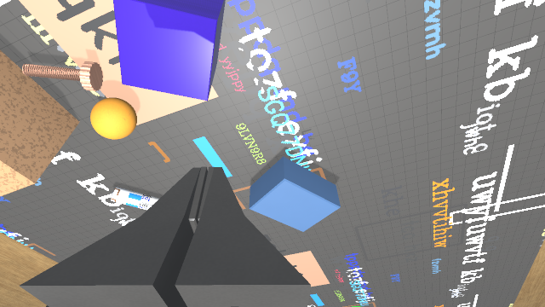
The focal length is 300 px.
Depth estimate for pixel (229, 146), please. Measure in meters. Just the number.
0.263

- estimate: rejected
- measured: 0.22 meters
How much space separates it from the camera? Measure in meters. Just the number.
0.22

